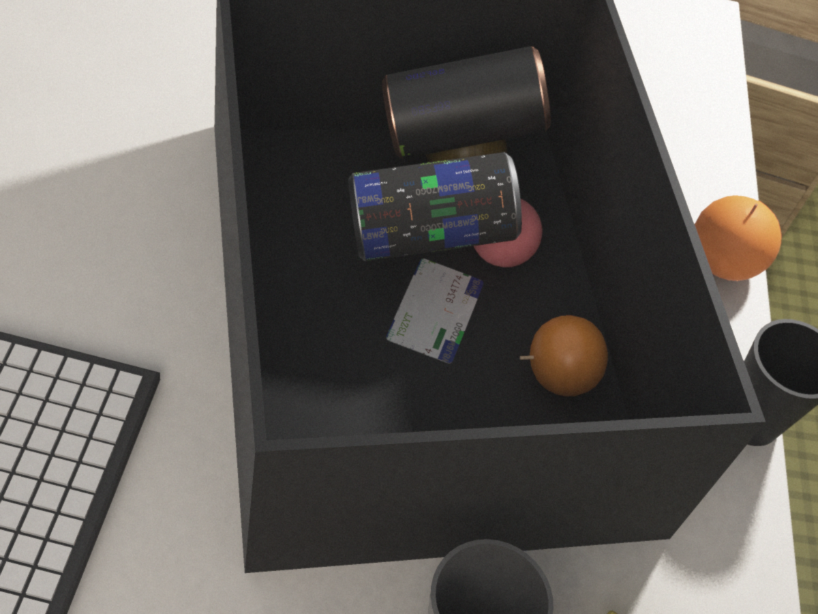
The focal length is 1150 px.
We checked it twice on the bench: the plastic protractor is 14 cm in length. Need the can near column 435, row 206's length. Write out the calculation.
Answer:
Depth ≈ 82.6 cm
Endpoints: (352, 218), (519, 195)
Span in the image = √((519 − 352)² + (218 − 195)²) = 169 px
Real span = depth × span in the image ÷ focal length = 82.6 × 169 ÷ 1150 = 12.1 cm
